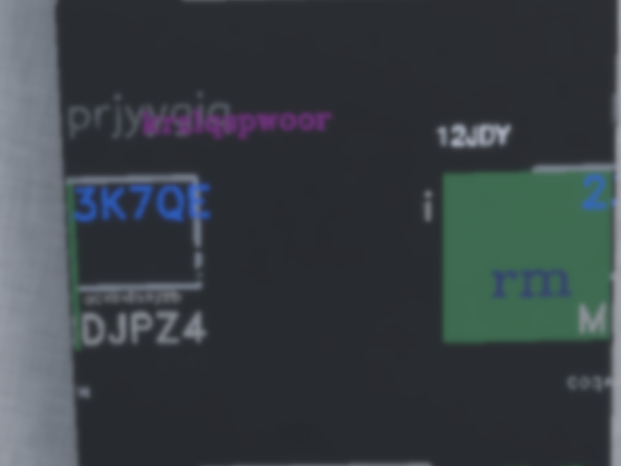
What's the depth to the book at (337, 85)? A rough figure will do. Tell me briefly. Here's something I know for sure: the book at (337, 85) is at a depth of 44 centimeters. The depth of the book at (337, 85) is 44 centimeters.
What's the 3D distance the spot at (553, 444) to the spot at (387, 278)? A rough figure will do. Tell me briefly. The Euclidean distance from the spot at (553, 444) to the spot at (387, 278) measures 8 centimeters.
